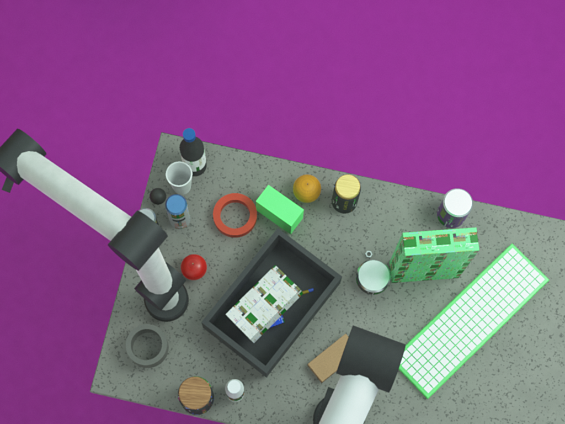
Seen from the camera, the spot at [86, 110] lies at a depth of 12ft.
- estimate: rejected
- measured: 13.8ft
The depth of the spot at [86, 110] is 13.8ft.
